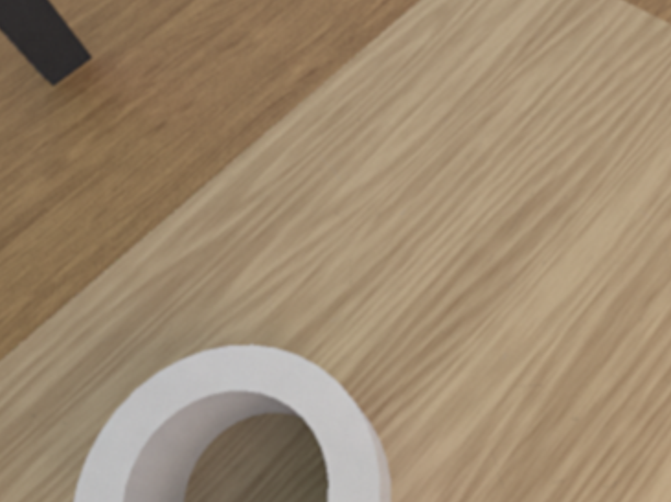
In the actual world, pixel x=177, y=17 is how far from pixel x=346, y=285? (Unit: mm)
1469 mm
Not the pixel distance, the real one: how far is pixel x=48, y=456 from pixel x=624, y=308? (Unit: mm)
287 mm
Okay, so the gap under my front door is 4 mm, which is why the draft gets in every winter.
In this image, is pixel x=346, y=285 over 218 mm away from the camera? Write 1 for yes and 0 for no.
1
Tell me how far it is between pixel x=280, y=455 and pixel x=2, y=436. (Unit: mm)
137 mm
